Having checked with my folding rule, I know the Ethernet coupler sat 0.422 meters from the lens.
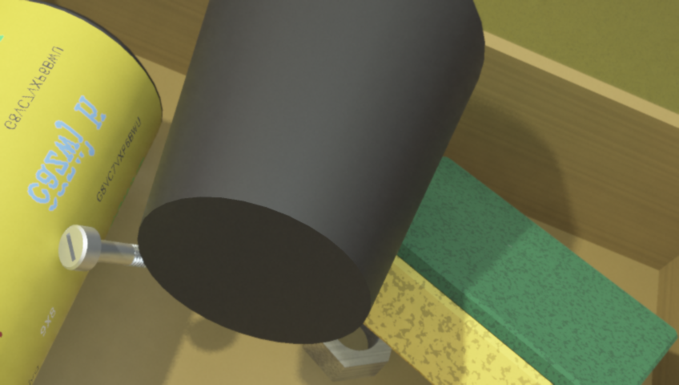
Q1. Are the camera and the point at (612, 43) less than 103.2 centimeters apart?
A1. nope

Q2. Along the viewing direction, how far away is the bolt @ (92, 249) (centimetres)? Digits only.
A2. 23

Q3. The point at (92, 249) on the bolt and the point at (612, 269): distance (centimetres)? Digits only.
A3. 20.8

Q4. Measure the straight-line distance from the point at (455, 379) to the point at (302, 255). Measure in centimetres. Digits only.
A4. 8.5

